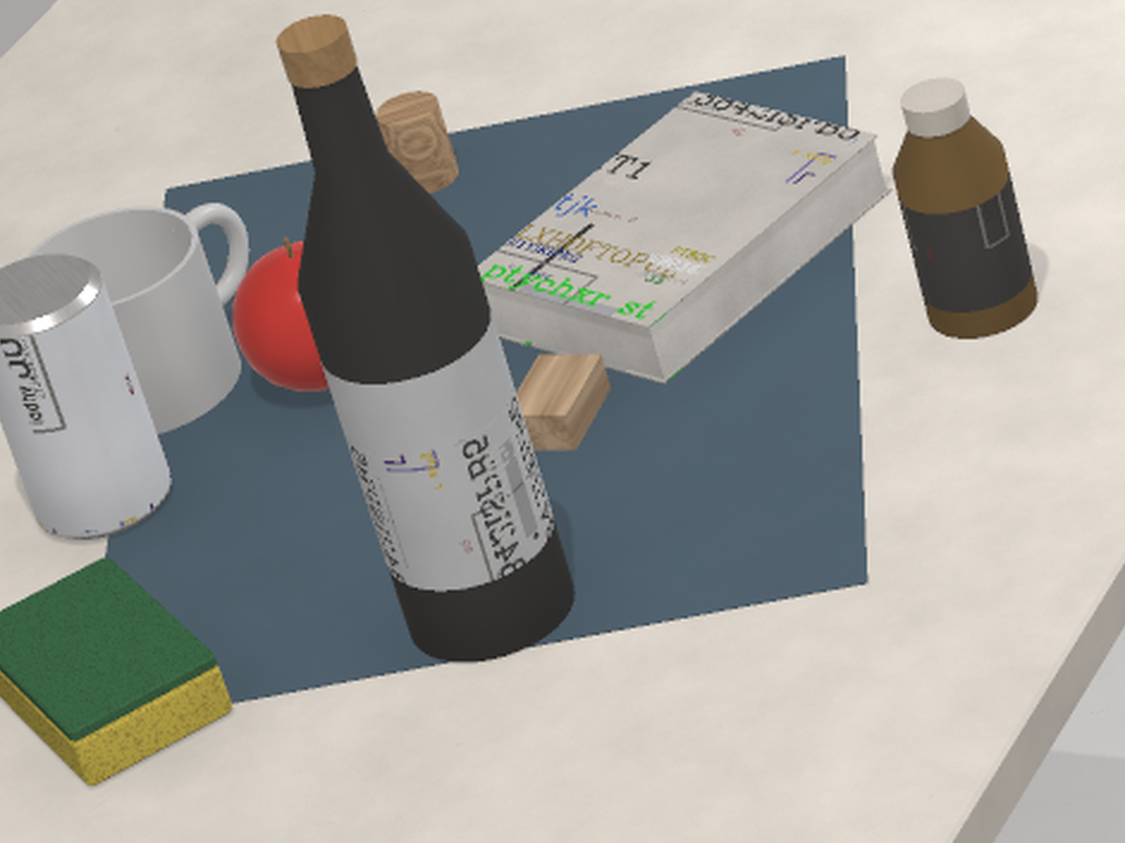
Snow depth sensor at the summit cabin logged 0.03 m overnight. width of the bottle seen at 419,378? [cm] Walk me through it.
Distance from the camera ≈ 224.2 cm
Opposite edges: (323, 362), (489, 310)
Span in pixels = √((489 - 323)² + (362 - 310)²) = 174 px
Focal length ≈ 5270 px
Real span = distance from the camera · span in pixels / focal length = 224.2 · 174 / 5270 = 7.4 cm
